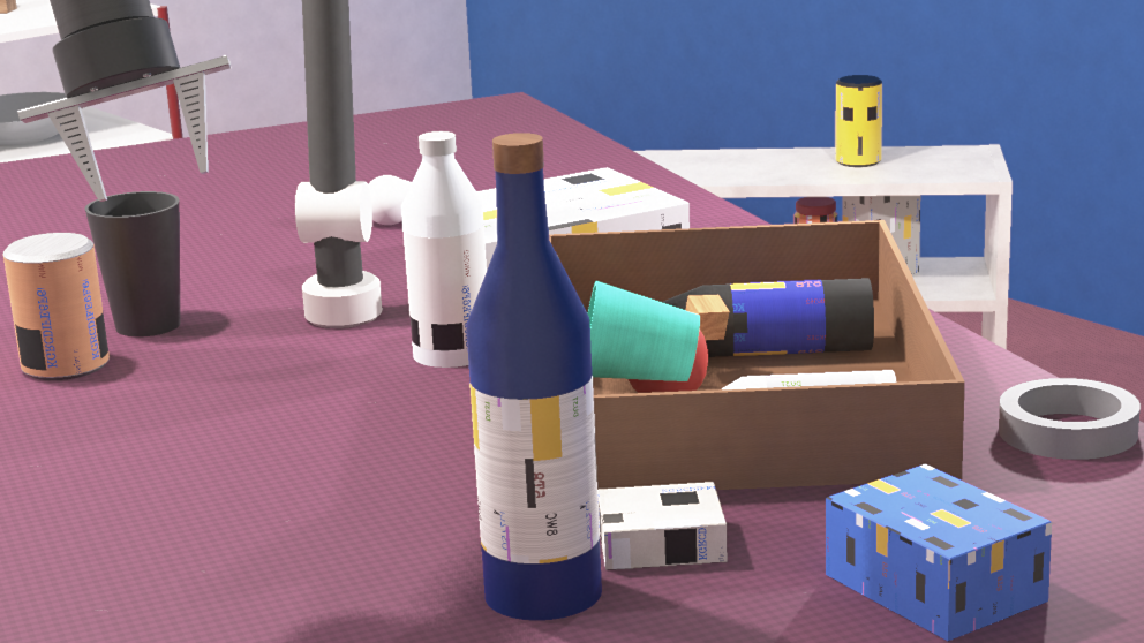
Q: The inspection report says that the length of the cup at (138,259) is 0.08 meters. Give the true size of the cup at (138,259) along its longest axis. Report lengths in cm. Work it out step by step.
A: Actual span ≈ 8.0 cm (given)
So the length is 8.0 cm.
